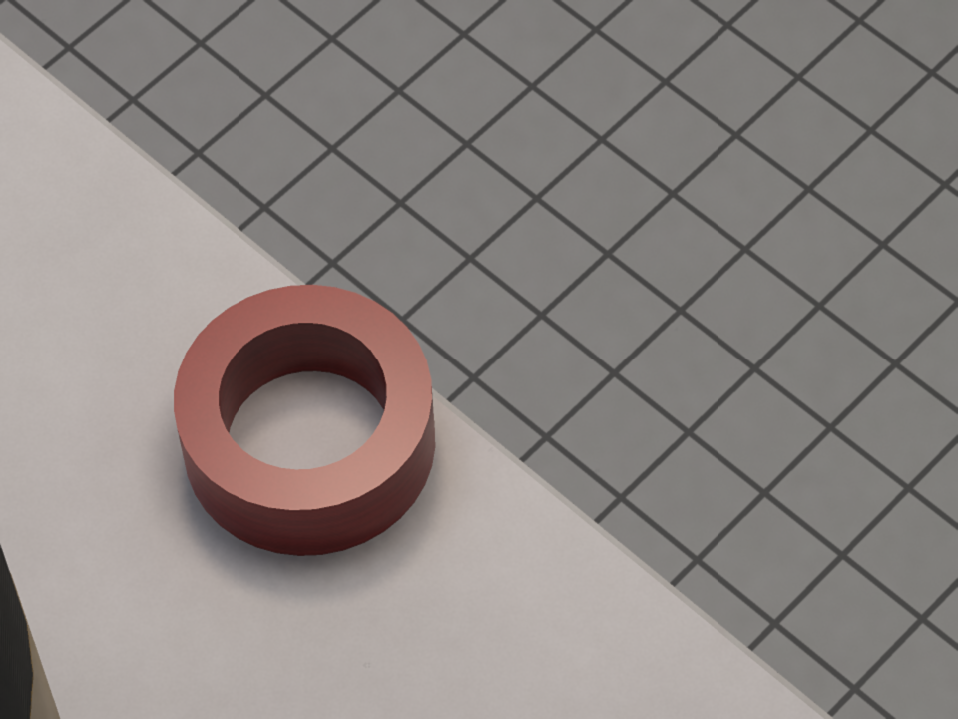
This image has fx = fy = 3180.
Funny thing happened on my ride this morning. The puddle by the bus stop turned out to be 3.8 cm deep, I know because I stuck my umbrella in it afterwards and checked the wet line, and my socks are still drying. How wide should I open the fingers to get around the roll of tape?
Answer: 4.8 cm
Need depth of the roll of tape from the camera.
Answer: 61.8 cm
